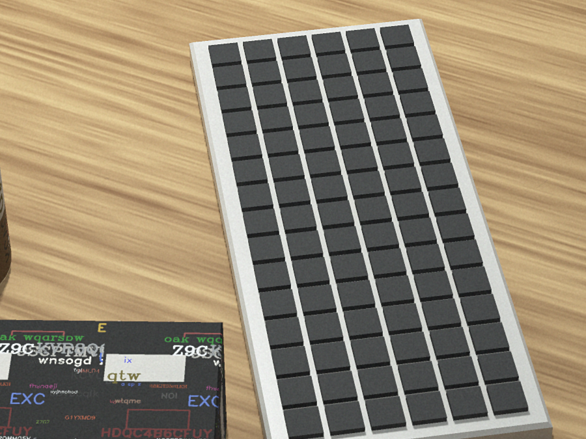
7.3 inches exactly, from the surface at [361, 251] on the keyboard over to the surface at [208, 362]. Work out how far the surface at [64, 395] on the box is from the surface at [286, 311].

~7.1 inches

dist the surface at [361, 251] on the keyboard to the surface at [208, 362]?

7.3 inches

